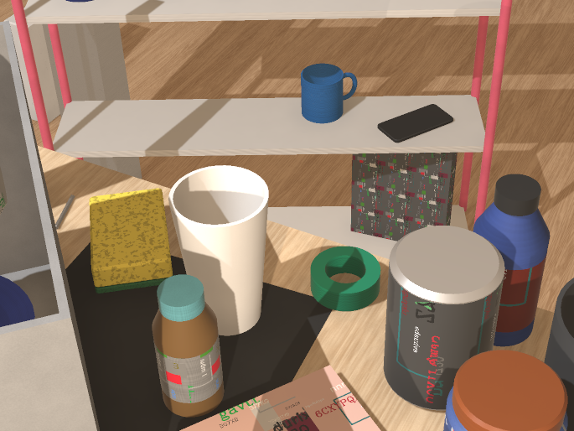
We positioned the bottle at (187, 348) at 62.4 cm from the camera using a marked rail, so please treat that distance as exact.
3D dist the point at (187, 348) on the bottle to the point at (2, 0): 281.1 cm
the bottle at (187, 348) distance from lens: 62.4 cm
